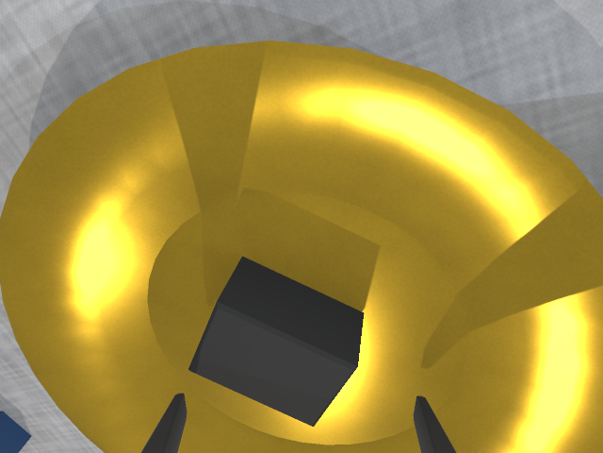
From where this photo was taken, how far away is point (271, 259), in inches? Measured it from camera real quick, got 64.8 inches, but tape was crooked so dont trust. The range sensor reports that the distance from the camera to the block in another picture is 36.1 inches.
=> around 5.4 inches
